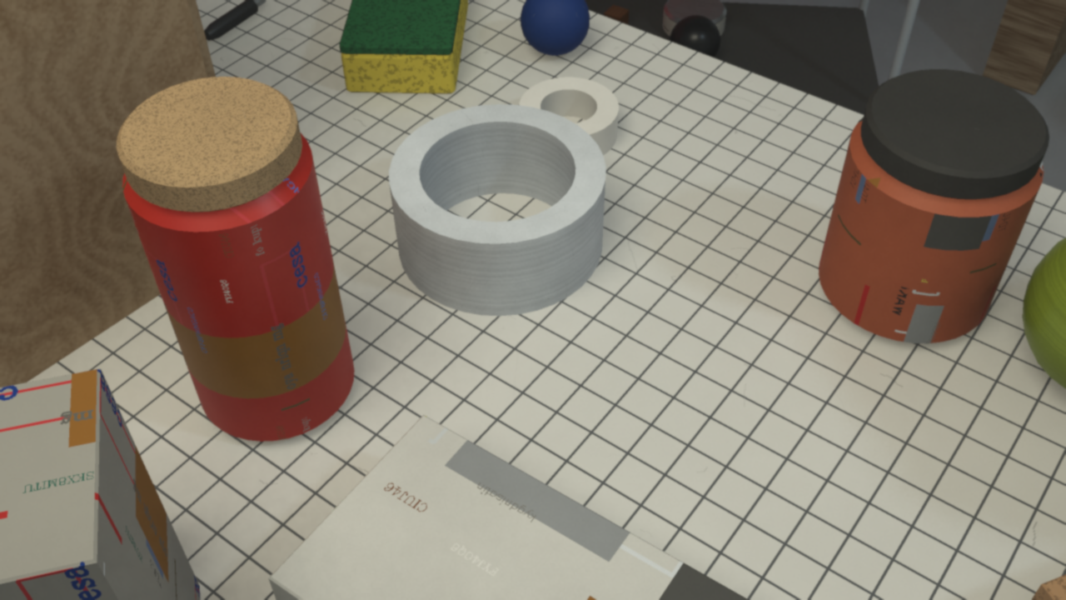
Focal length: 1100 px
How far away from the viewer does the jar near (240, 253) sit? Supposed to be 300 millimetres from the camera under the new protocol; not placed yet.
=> It's about 395 millimetres away.
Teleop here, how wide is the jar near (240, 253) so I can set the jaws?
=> I'd put it at 67 millimetres.
